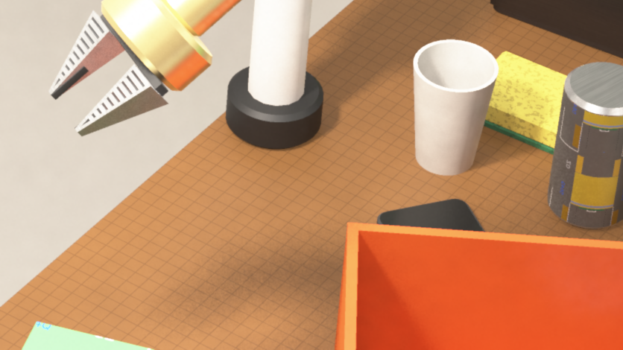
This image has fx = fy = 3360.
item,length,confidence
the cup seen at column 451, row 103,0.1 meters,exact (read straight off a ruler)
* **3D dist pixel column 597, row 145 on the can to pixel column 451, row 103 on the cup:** 0.1 meters.
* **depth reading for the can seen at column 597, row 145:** 2.4 meters.
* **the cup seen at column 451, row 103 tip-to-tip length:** 0.1 meters.
